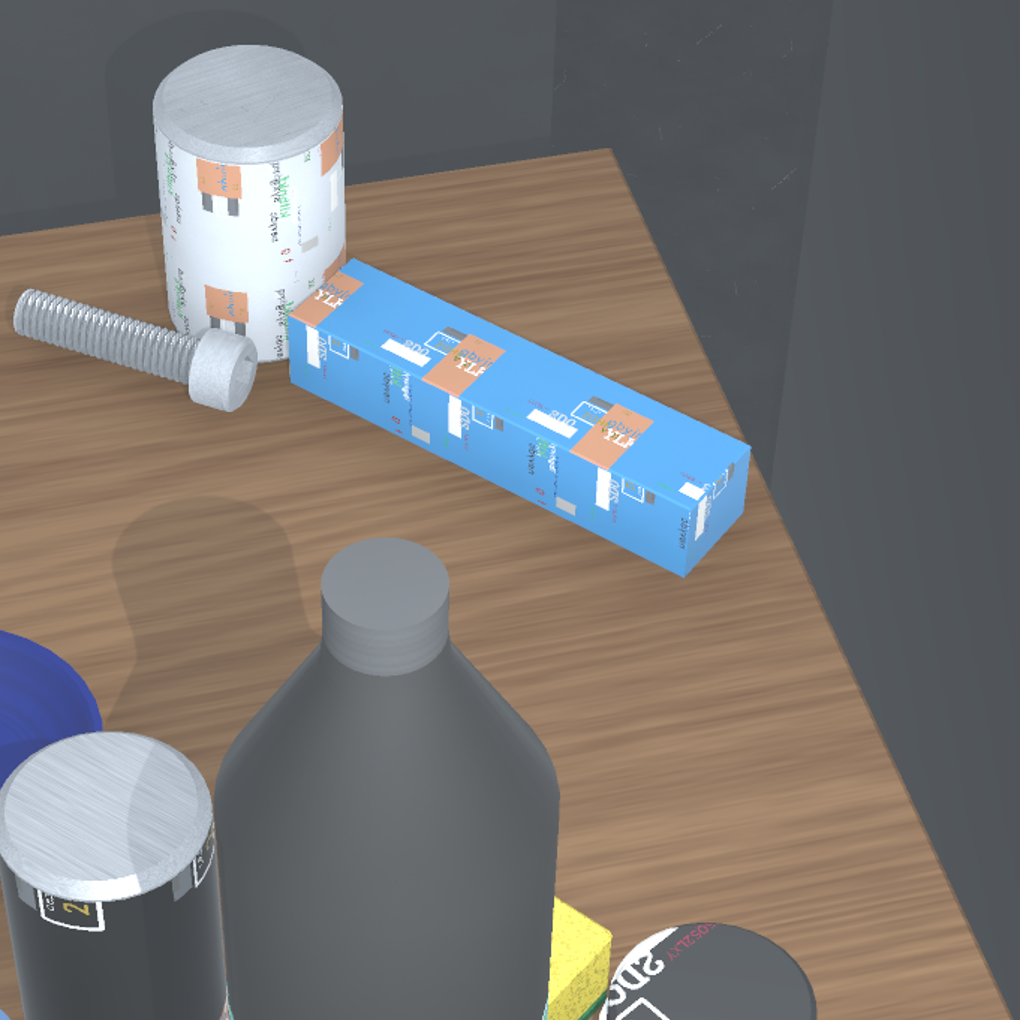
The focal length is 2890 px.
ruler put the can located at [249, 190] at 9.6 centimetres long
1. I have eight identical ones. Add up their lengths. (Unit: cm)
76.8 centimetres
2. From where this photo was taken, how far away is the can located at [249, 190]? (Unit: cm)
90.5 centimetres
